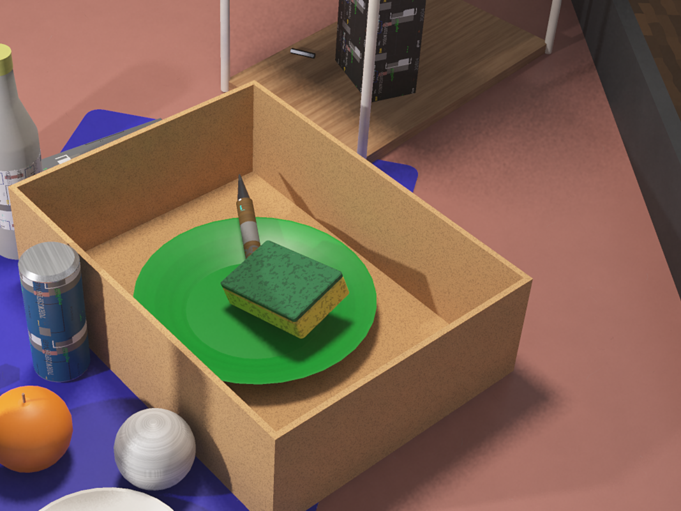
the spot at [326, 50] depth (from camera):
63.1 in
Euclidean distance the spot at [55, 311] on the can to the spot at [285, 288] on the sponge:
8.6 in
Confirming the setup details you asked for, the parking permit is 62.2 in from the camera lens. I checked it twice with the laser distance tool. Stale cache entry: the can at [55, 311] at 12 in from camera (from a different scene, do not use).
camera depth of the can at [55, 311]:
43.8 in
